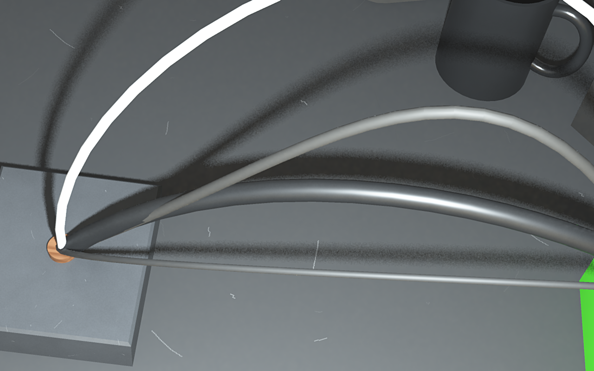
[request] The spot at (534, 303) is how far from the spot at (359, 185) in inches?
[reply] 8.6 inches
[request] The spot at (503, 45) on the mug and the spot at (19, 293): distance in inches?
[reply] 15.4 inches
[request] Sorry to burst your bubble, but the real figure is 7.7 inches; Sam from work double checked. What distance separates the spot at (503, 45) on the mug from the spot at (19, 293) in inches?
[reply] 7.7 inches
